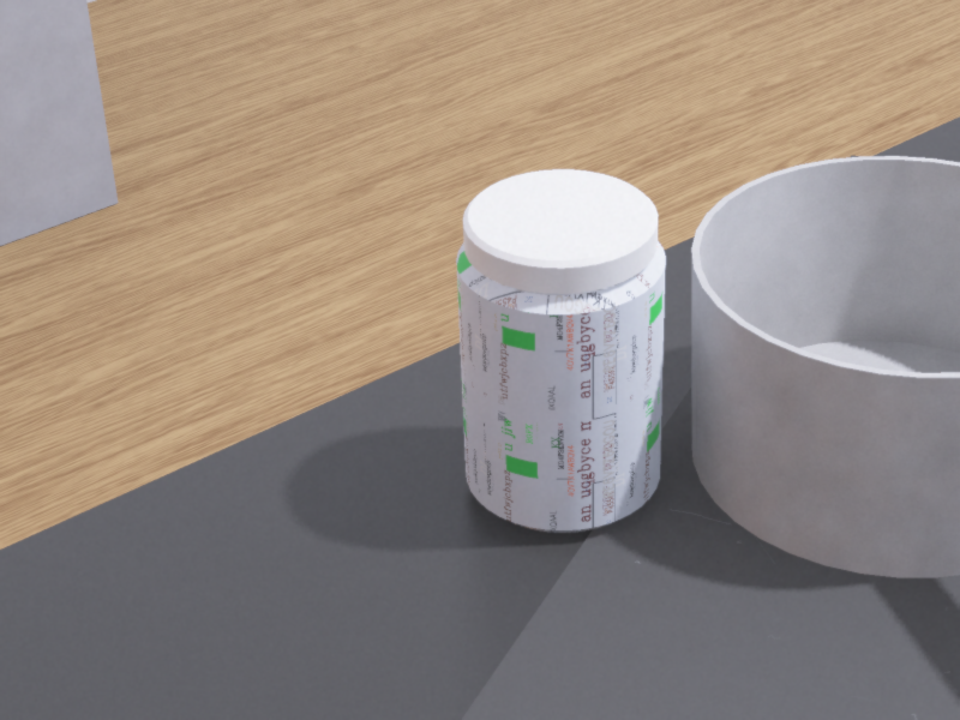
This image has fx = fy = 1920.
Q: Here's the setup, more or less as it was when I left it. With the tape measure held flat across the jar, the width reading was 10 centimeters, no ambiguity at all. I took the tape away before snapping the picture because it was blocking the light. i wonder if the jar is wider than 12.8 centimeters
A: No.
